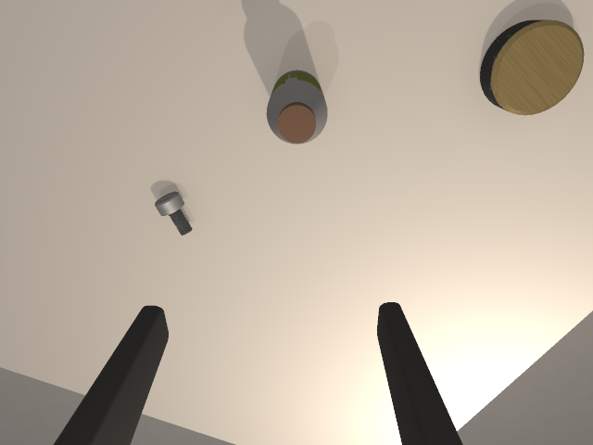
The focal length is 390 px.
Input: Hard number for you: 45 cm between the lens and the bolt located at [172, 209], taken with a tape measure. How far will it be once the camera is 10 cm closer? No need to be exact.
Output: 35 cm
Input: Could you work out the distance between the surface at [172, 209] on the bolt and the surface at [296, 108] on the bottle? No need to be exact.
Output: 22 cm
